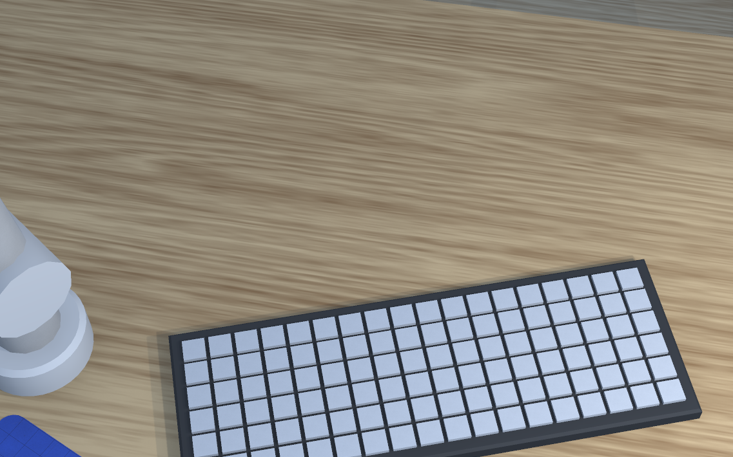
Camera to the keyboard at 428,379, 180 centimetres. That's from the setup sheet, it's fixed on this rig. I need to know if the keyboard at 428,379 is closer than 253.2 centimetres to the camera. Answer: Yep
